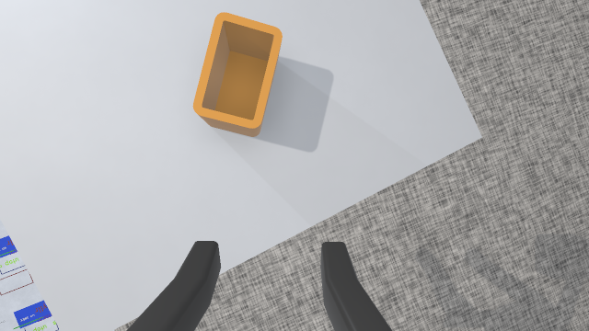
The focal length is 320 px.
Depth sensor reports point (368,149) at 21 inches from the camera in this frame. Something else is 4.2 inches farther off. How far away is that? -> 25.2 inches
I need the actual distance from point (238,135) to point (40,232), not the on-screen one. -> 12.6 inches
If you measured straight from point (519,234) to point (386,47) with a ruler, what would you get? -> 15.7 inches
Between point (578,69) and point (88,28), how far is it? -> 32.4 inches
